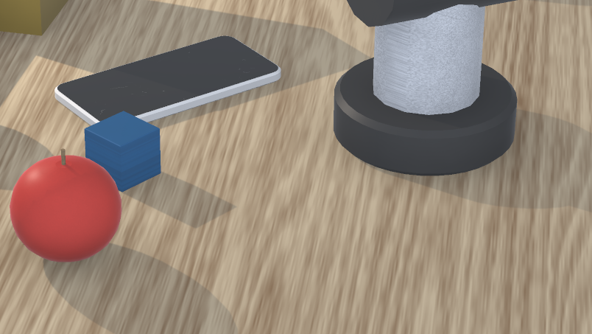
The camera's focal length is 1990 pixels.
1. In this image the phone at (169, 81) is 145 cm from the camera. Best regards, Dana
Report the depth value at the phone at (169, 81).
145 cm.
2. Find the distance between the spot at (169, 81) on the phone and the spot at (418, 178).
About 21 cm.
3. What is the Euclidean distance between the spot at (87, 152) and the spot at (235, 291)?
About 18 cm.
